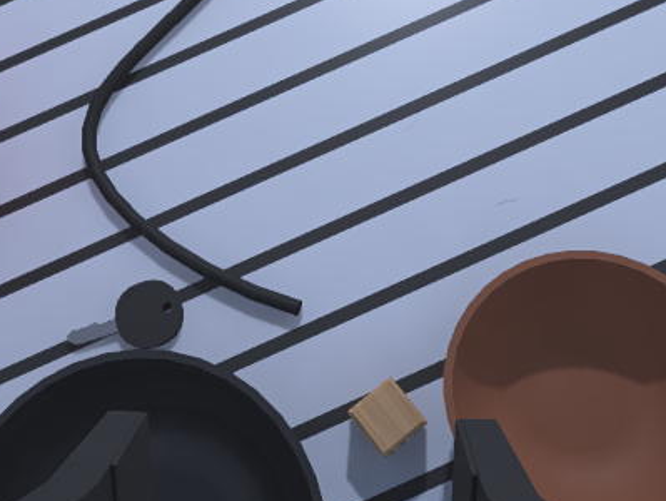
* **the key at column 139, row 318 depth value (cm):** 29.9
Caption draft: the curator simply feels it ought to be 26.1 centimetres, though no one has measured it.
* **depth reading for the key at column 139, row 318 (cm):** 29.9
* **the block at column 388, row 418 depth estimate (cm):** 26.4
